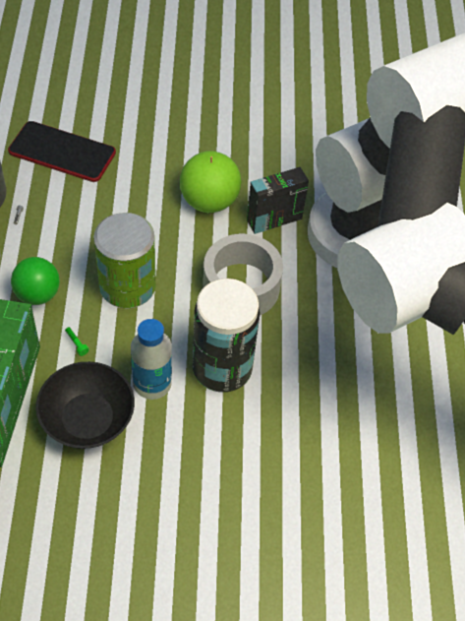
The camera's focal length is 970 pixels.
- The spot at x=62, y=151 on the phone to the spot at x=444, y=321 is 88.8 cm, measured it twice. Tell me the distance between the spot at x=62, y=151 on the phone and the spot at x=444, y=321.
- 88.8 cm
